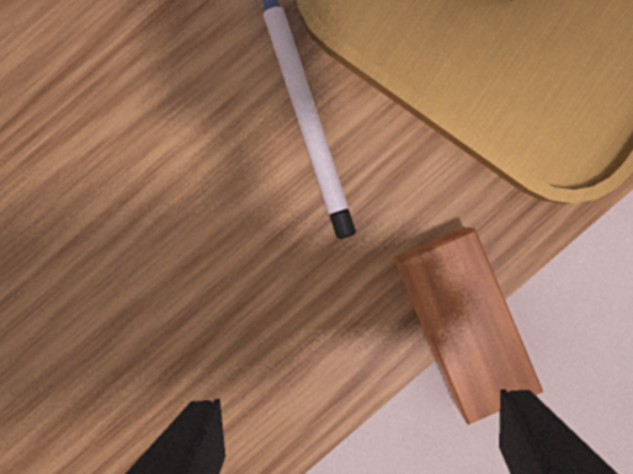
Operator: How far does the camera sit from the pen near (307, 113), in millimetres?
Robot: 195
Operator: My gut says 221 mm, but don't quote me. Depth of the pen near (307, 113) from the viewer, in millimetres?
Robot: 195
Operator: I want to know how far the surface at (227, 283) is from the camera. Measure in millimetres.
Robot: 207
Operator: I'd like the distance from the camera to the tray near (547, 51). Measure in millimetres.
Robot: 196
